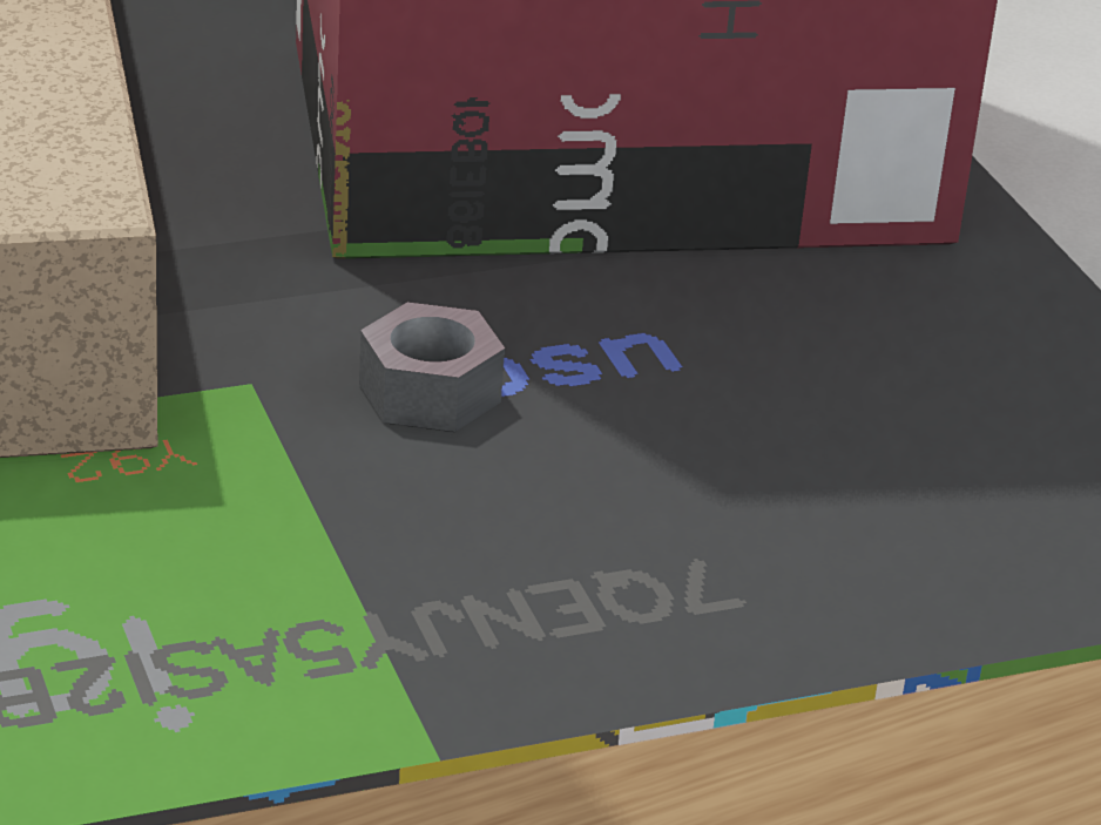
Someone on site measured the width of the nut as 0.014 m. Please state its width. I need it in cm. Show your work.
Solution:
Physical span = 1.4 cm (from the question)
There's nothing to calculate: the width is 1.4 cm.
